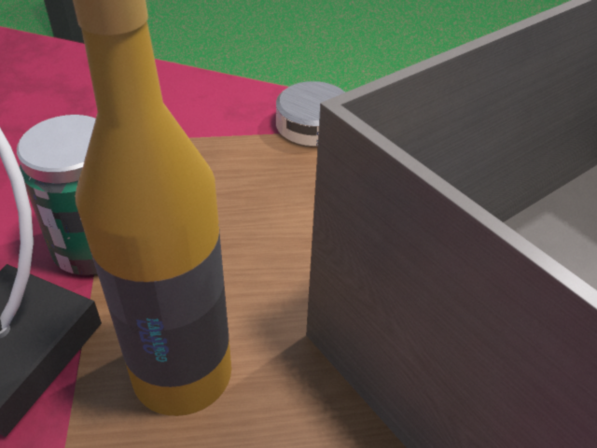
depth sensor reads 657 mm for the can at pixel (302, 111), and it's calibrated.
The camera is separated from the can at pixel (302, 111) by 657 mm.
